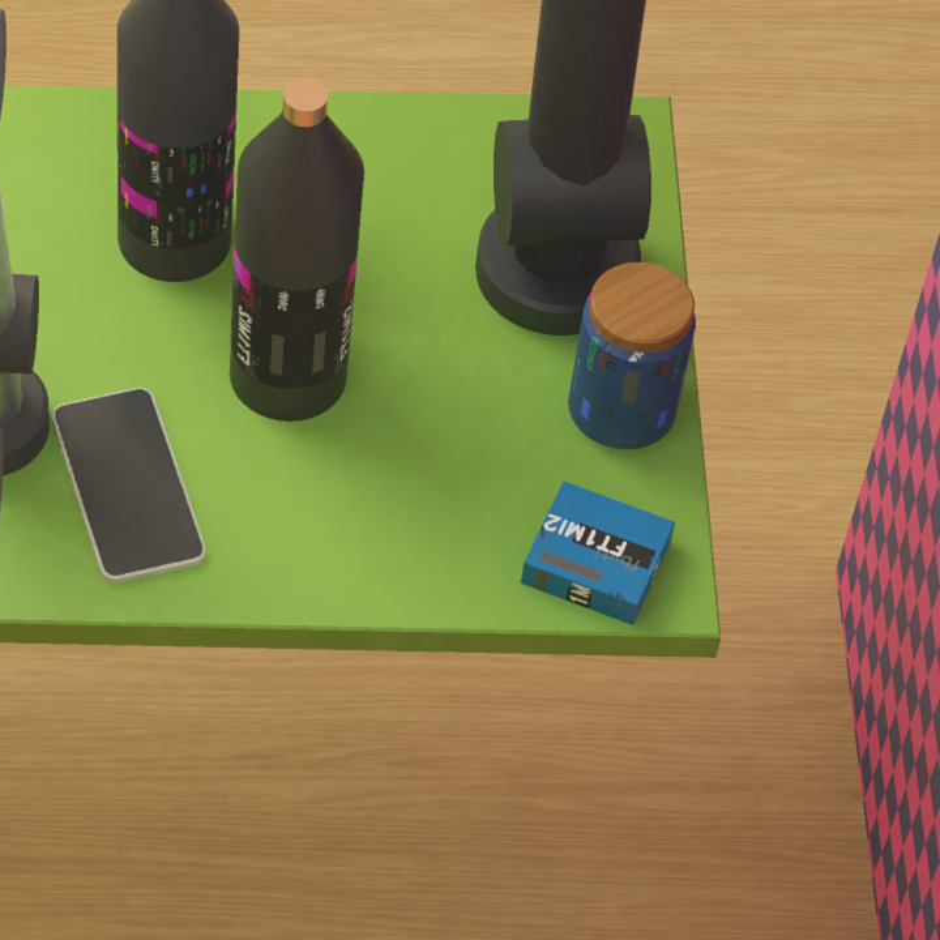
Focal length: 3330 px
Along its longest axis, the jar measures 0.14 m.
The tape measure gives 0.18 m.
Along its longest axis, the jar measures 0.18 m.
